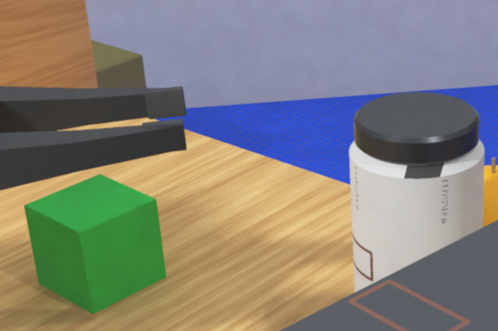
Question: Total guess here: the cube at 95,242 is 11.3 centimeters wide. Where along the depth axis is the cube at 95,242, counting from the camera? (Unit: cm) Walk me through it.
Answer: True size ~ 8.5 cm
Edge pixels: (36, 268), (158, 218)
Size in the image = sqrt((158 - 36)**2 + (268 - 218)**2) = 132 px
Focal length ~ 1150 px
Depth = focal length * true size / size in the image = 1150 * 8.5 / 132 = 74.1 cm
